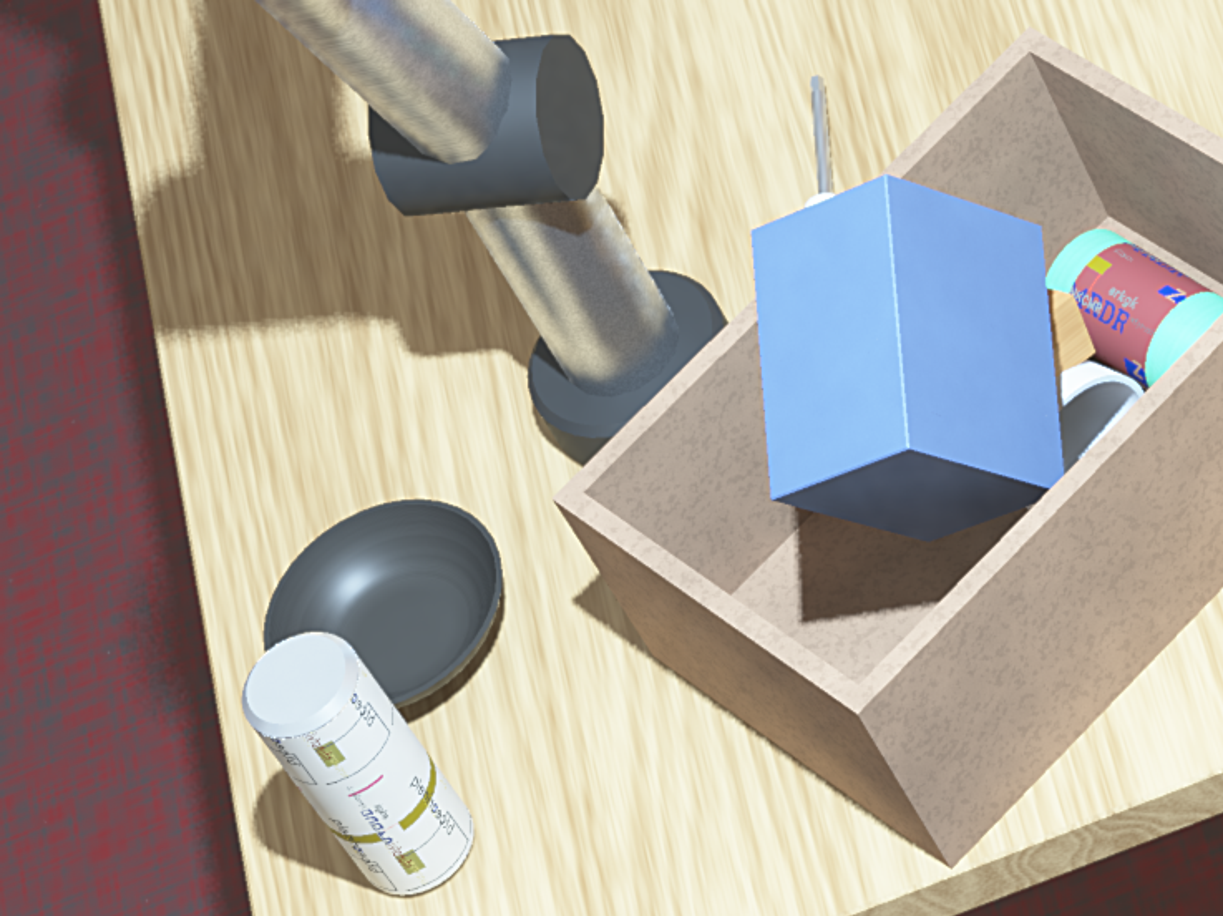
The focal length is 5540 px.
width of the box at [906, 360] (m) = 0.12
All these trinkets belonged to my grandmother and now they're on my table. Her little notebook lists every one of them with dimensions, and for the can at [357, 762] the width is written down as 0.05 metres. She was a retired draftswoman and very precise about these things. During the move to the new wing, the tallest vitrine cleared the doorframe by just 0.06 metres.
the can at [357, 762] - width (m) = 0.05
